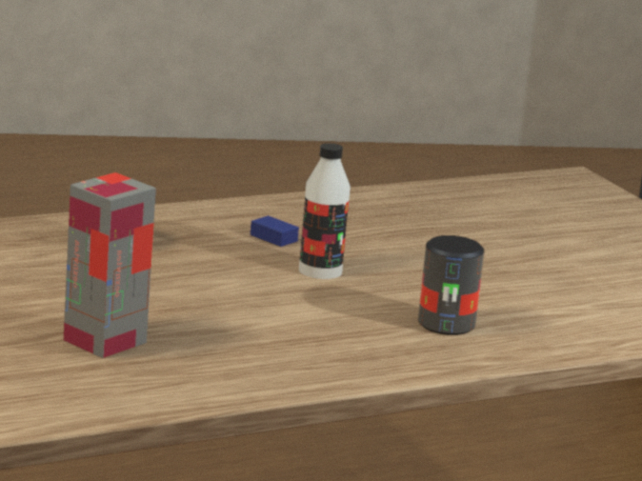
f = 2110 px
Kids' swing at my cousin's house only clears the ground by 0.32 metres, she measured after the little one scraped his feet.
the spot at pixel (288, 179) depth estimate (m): 5.44
